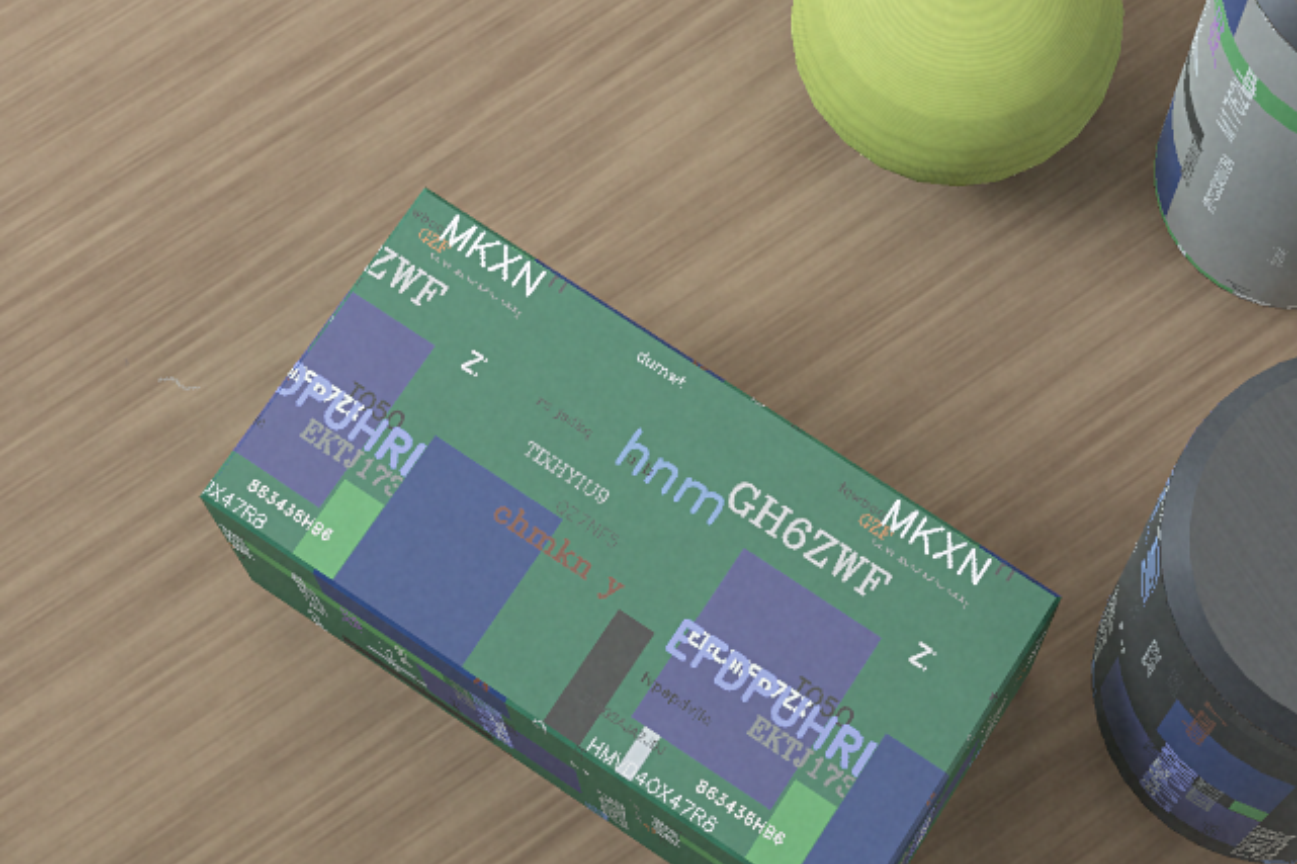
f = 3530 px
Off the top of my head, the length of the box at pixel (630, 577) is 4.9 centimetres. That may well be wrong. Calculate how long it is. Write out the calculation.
Depth ~ 59.9 cm
Endpoints: (301, 355), (954, 790)
Apparent span = sqrt((954 - 301)**2 + (790 - 355)**2) = 785 px
Physical span = depth * apparent span / focal length = 59.9 * 785 / 3530 = 13.3 cm
